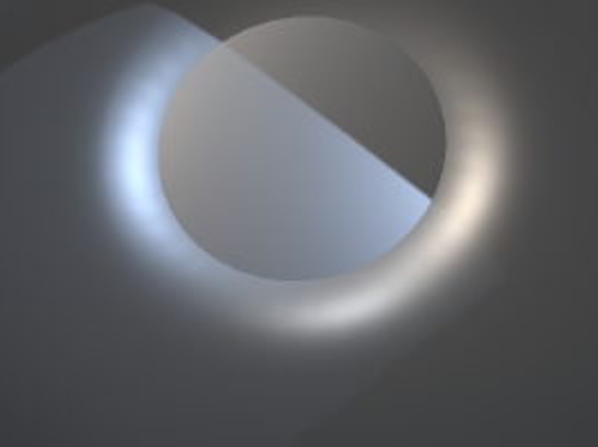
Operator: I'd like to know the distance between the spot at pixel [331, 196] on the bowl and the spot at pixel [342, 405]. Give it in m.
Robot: 0.05
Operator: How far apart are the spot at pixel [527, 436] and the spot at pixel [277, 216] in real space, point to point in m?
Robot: 0.073
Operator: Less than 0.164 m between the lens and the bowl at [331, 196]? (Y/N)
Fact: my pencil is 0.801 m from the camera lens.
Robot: N.
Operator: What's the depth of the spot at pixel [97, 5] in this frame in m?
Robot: 0.187
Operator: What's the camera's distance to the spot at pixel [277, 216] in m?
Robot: 0.229
